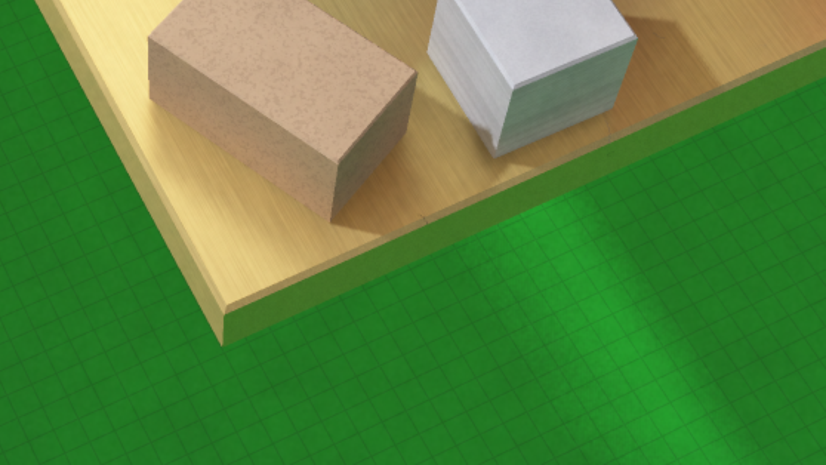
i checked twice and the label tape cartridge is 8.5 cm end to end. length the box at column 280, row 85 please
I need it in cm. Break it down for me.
Distance from the camera: about 66.8 cm
Edge pixels: (173, 10), (386, 155)
Span in pixels = sqrt((386 - 173)^2 + (155 - 10)^2) = 258 px
Focal length: about 2010 px
Actual span = distance from the camera * span in pixels / focal length = 66.8 * 258 / 2010 = 8.6 cm
